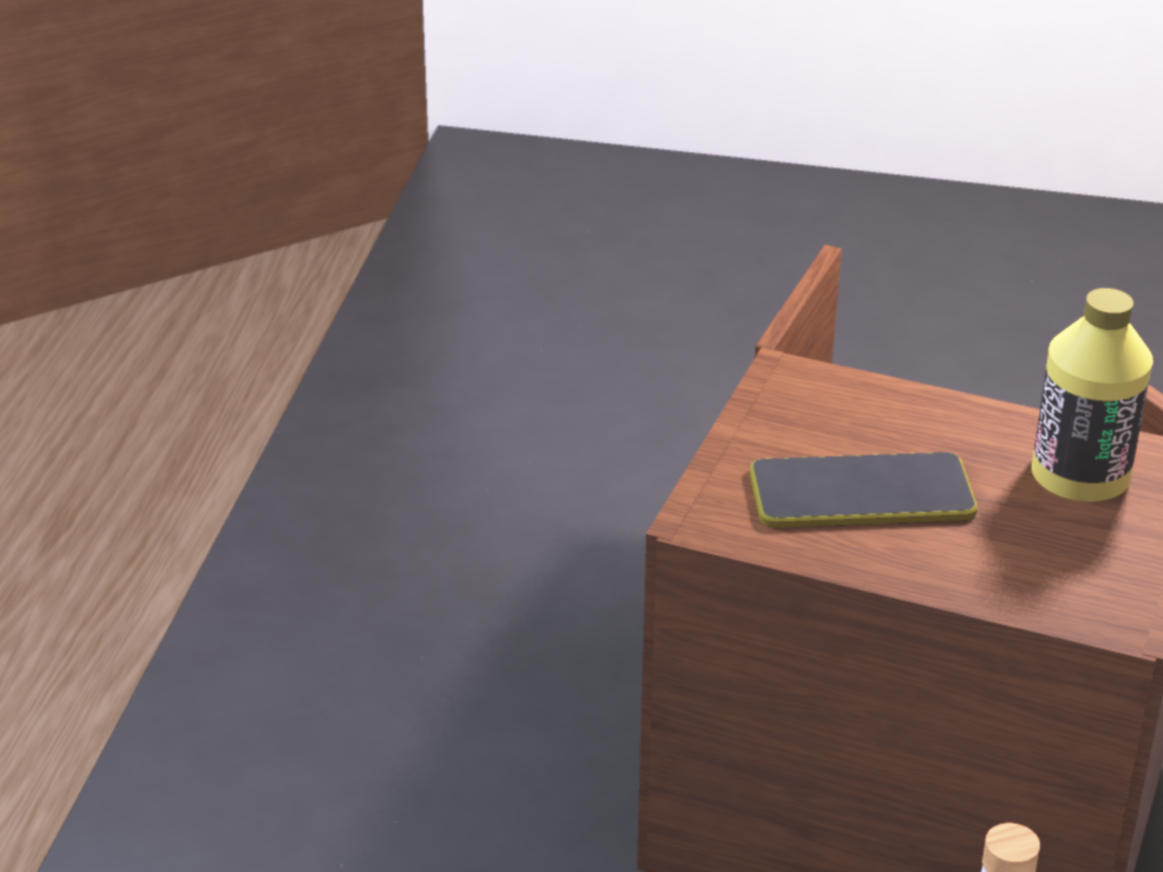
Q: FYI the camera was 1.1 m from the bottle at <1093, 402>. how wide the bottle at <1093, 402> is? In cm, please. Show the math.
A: Distance: about 110.0 cm (from the question)
Opposite edges: (1044, 386), (1144, 402)
Apparent span = sqrt((1144 - 1044)^2 + (402 - 386)^2) = 101 px
Focal length: about 2270 px
True span = distance * apparent span / focal length = 110.0 * 101 / 2270 = 4.9 cm
